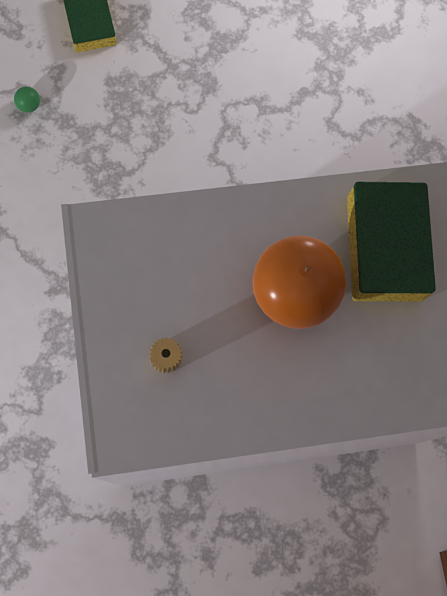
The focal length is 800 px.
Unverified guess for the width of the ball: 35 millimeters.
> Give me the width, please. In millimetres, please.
38 millimeters
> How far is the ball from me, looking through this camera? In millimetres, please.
1224 millimeters
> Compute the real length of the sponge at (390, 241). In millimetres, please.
110 millimeters
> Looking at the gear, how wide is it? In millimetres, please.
28 millimeters
